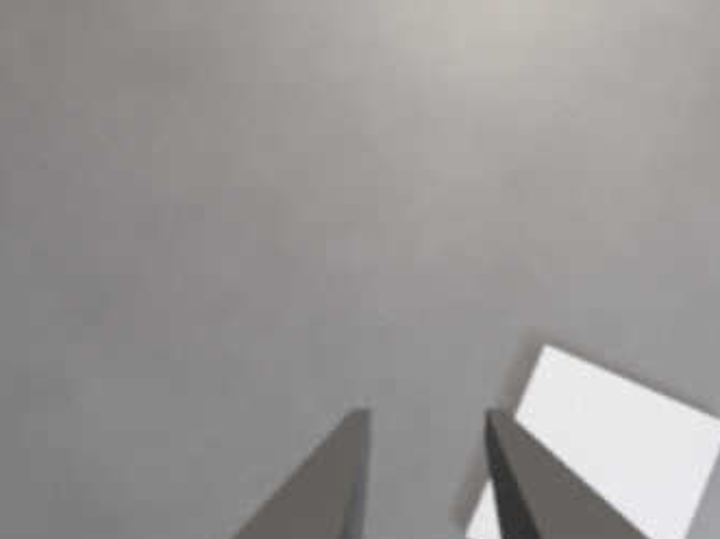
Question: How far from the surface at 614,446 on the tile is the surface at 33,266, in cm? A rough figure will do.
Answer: approx. 25 cm

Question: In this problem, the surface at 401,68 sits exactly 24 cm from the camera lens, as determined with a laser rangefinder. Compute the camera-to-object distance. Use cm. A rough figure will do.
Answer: 24 cm

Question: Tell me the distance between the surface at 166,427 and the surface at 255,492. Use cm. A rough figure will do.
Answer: approx. 4 cm

